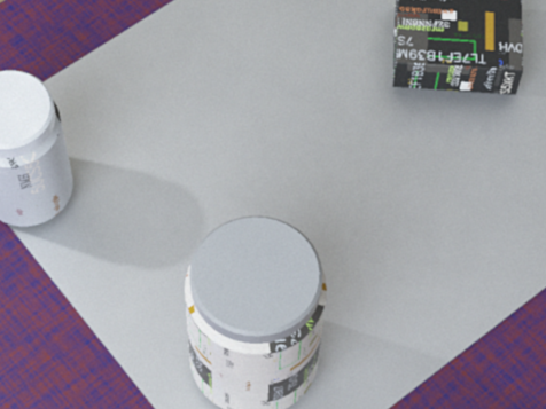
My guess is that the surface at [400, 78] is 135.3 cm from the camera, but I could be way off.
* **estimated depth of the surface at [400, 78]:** 103.4 cm
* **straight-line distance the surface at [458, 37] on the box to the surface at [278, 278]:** 28.3 cm
